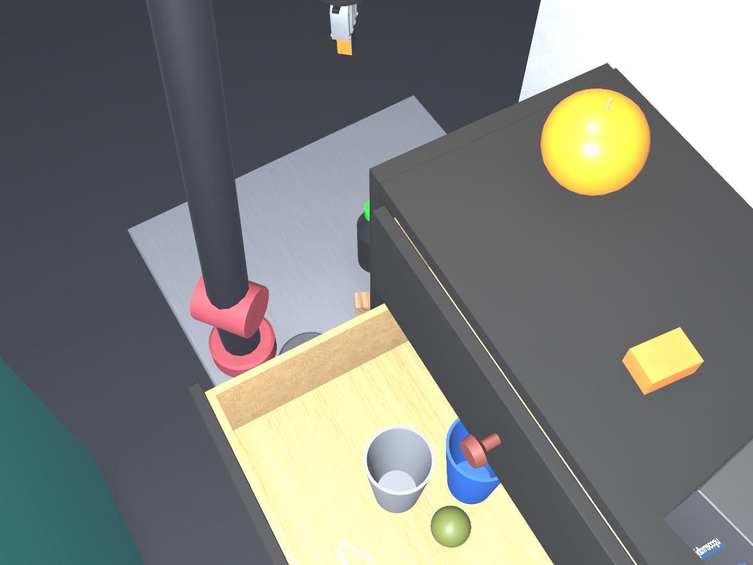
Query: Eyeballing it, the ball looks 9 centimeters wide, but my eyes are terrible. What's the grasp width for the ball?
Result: Roughly 3.9 centimeters.
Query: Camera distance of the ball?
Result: Estimated at 78.3 centimeters.
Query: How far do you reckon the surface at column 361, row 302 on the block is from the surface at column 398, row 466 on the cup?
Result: ~32.3 centimeters
